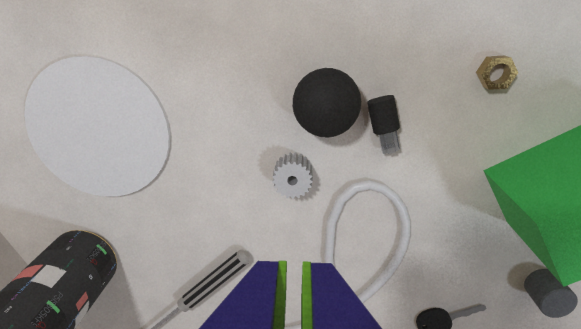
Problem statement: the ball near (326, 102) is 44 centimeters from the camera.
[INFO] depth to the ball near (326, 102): 44 centimeters.
